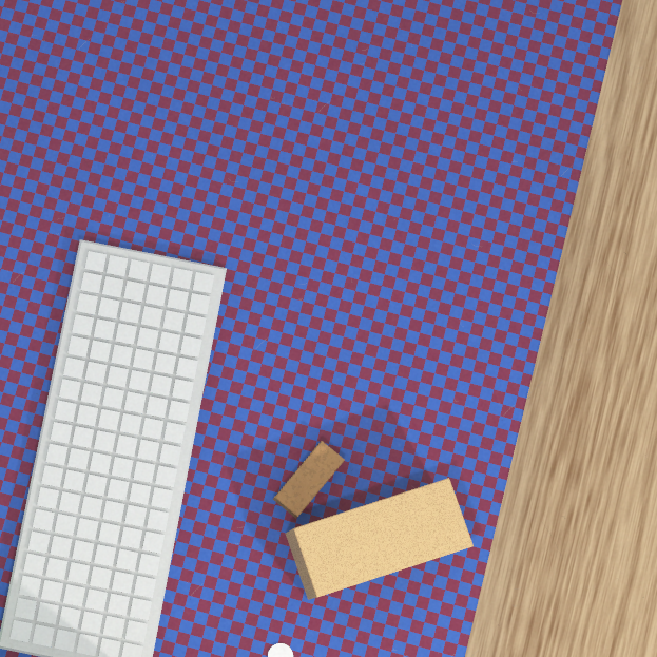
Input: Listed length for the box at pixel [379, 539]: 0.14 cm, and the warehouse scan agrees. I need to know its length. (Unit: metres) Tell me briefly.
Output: 0.14 cm can't be right. It looks like about 0.14 meters.
